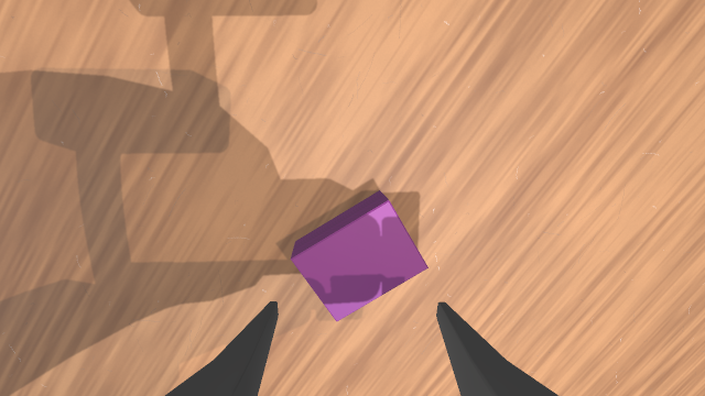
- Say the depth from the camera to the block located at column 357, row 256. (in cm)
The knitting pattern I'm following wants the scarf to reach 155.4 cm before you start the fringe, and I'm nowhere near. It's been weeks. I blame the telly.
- 13.8 cm
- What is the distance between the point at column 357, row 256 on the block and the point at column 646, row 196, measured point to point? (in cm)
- 18.6 cm
